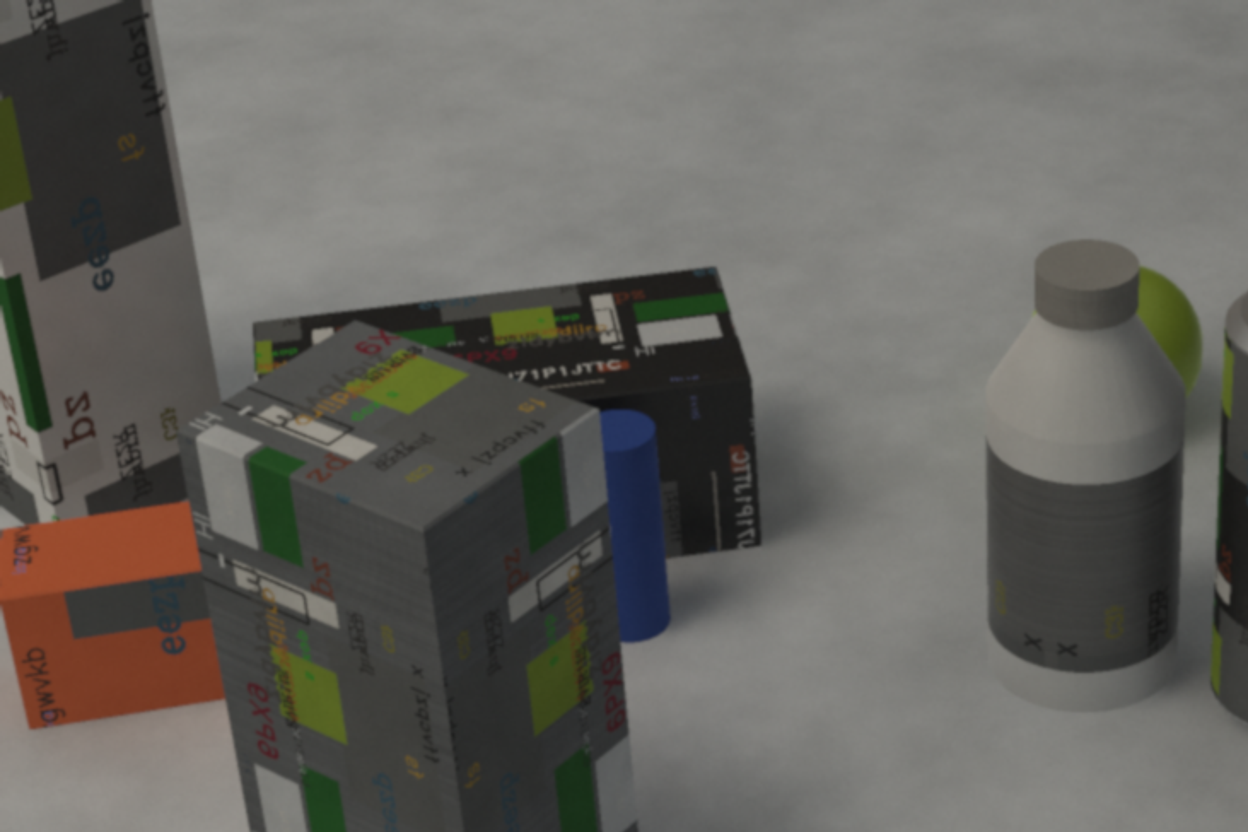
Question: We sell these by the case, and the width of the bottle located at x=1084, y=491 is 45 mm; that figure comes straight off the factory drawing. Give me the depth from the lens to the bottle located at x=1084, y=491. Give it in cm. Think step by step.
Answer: True size = 4.5 cm, as given
Edges: (987, 475), (1182, 475)
Size in the image = 1182 - 987 = 195 px
Focal length: about 3060 px
Depth = focal length * true size / size in the image = 3060 * 4.5 / 195 = 70.6 cm
